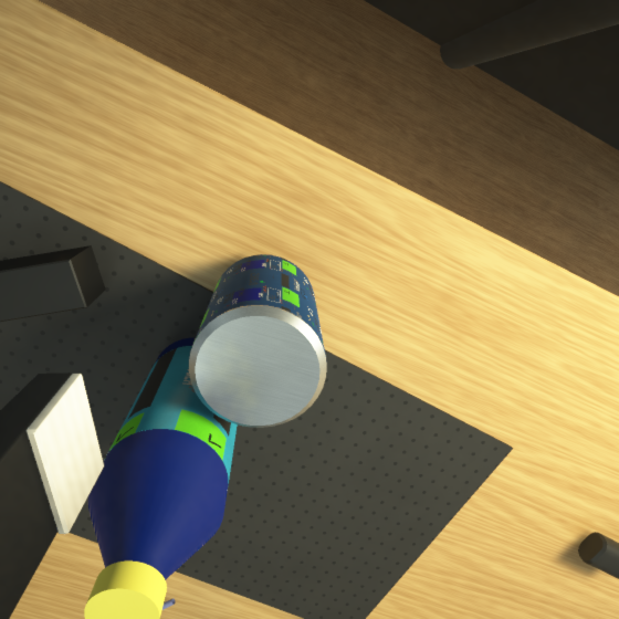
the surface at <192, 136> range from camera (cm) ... 31.9
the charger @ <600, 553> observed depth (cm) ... 44.9
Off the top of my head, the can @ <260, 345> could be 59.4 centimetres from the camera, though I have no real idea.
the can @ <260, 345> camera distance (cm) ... 25.2
